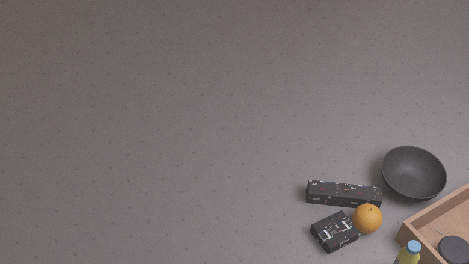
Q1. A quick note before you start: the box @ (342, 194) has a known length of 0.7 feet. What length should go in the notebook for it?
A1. 0.7 feet

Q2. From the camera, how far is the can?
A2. 6.3 feet

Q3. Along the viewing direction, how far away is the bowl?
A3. 6.9 feet

